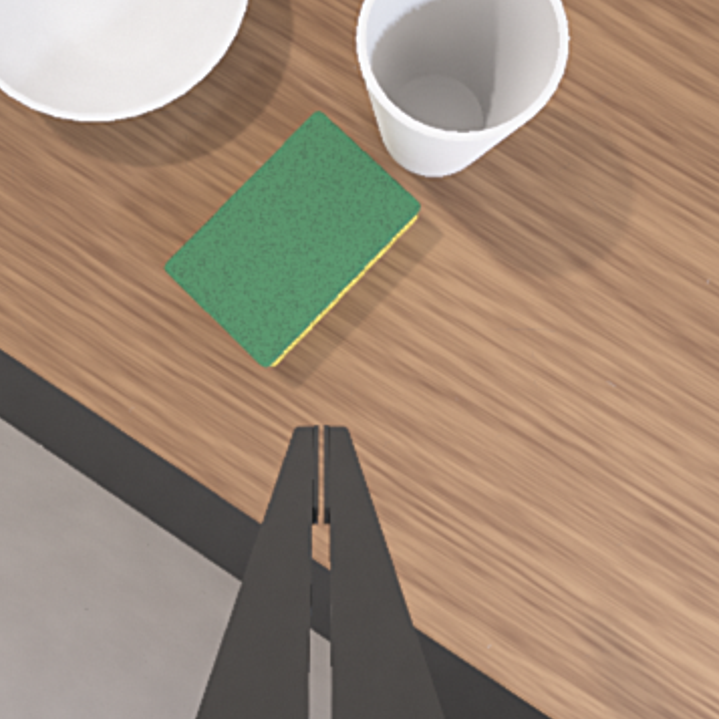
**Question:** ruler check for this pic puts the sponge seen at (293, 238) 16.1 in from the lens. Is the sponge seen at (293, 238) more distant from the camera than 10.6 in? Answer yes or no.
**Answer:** yes

